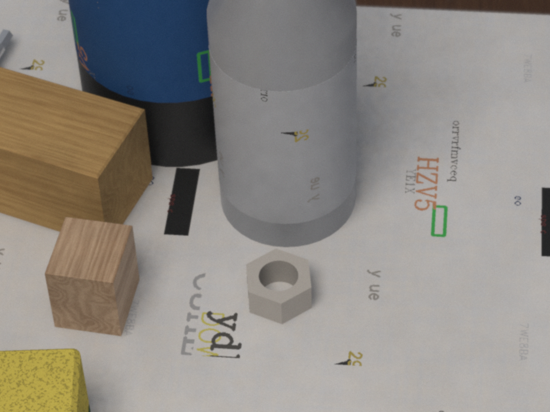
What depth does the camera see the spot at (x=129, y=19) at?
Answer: ~747 millimeters.
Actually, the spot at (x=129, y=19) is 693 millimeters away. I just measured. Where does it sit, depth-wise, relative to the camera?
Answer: 693 millimeters.
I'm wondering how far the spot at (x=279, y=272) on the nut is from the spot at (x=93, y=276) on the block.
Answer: ~76 millimeters.
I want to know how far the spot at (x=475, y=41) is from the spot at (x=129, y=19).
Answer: ~176 millimeters.
